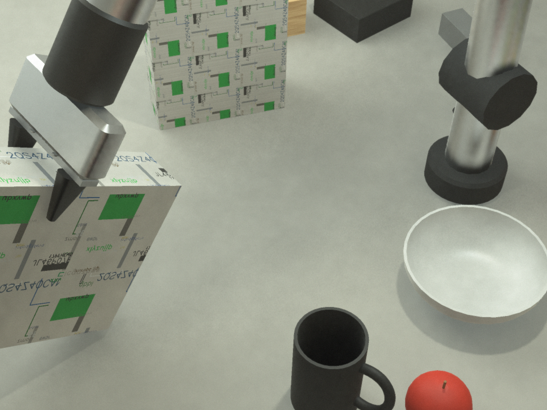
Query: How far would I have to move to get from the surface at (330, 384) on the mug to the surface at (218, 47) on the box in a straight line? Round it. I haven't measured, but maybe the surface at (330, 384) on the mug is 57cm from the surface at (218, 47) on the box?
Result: 46cm
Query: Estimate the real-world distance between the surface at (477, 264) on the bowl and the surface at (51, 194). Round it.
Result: 48cm
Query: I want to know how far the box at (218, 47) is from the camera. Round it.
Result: 102cm
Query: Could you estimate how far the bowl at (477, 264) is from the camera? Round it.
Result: 94cm
